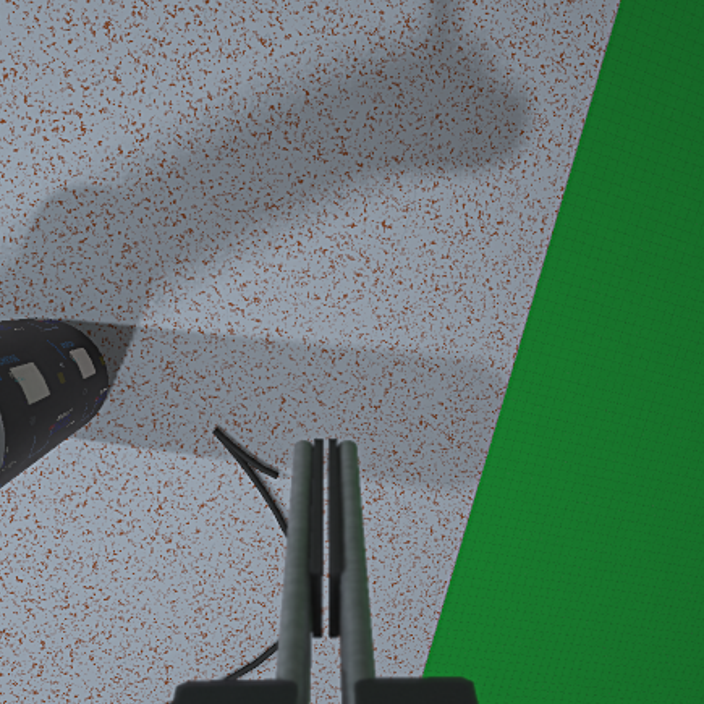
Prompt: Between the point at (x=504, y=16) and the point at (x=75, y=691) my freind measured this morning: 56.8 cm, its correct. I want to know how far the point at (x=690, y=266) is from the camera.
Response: 127.6 cm

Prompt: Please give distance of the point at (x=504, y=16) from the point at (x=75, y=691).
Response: 56.8 cm

